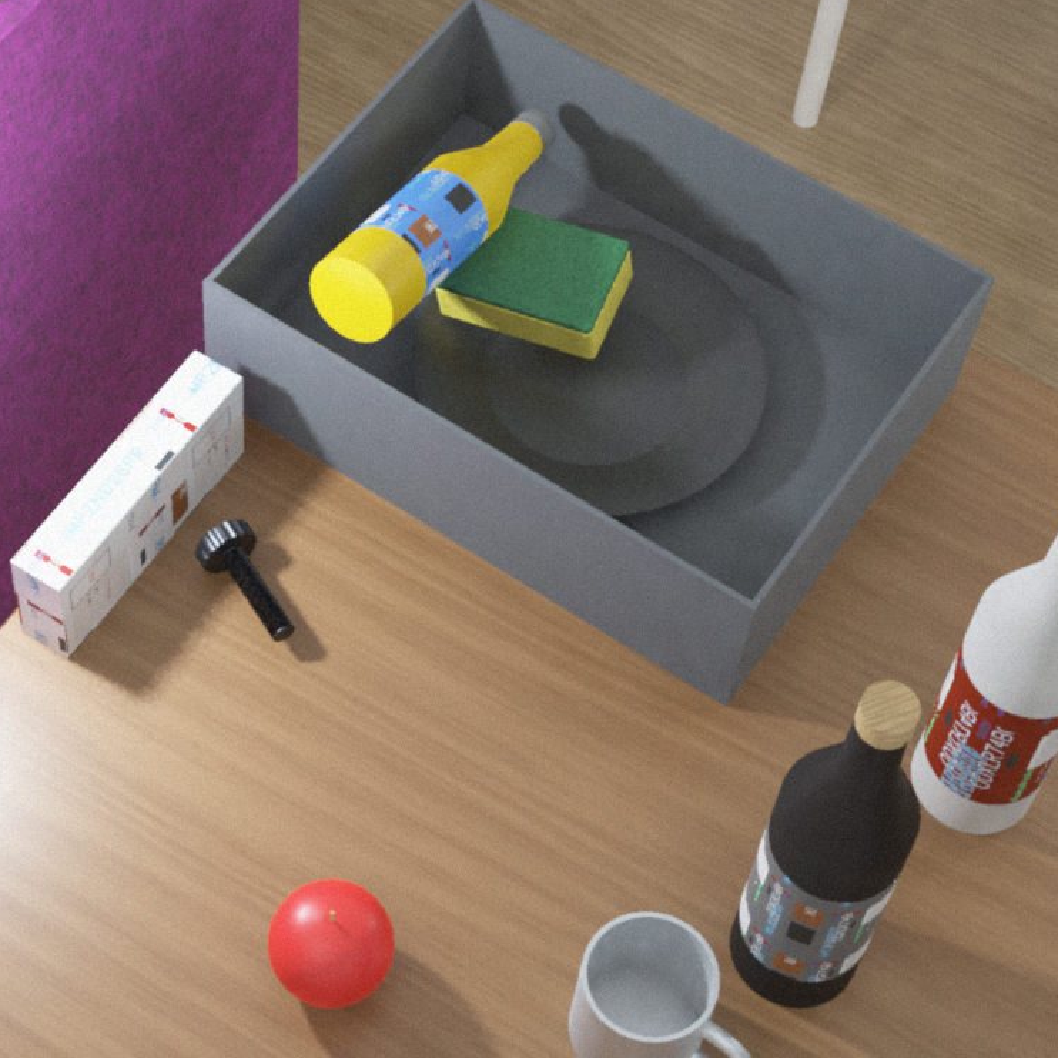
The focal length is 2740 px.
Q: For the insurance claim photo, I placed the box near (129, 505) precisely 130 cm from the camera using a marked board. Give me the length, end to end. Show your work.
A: Distance = 130.0 cm (your figure)
Edge pixels: (23, 629), (237, 375)
Size in the image = sqrt((237 - 23)^2 + (629 - 375)^2) = 332 px
Actual size = distance * size in the image / focal length = 130.0 * 332 / 2740 = 15.8 cm
